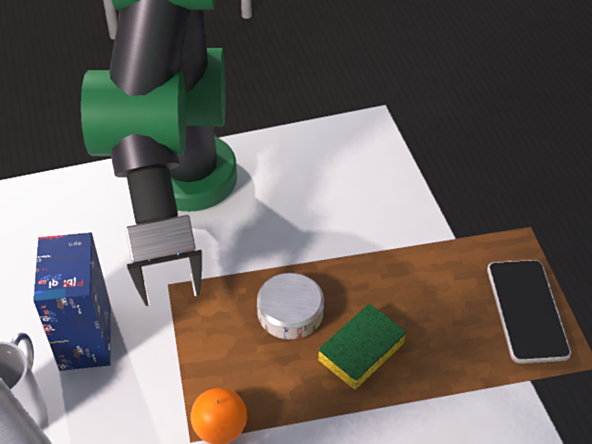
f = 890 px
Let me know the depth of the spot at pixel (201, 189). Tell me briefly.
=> Depth: 1252mm.
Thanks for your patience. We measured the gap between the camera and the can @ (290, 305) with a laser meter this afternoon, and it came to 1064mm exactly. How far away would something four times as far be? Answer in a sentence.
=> That would be 4256mm.
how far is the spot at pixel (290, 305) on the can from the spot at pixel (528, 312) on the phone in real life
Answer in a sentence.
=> It comes to 292mm.
